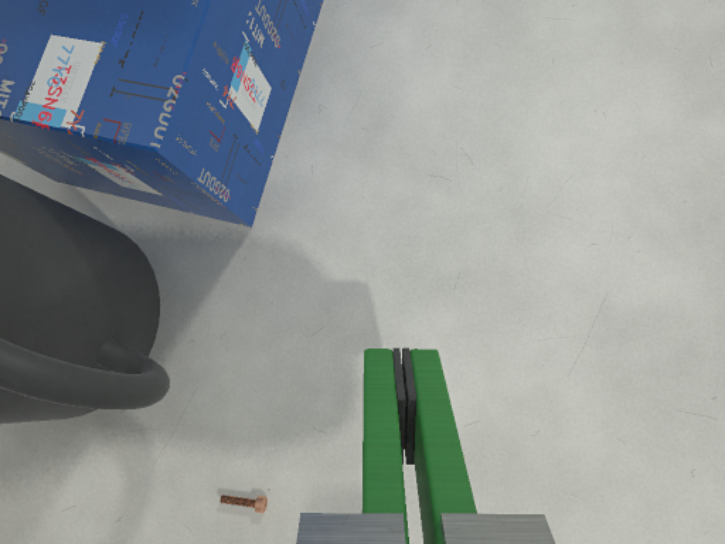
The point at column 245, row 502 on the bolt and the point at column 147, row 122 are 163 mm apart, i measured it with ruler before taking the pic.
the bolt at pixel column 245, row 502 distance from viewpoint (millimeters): 242
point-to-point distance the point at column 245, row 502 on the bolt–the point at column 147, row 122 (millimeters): 163
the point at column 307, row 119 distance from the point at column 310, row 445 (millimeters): 160
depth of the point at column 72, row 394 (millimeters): 164
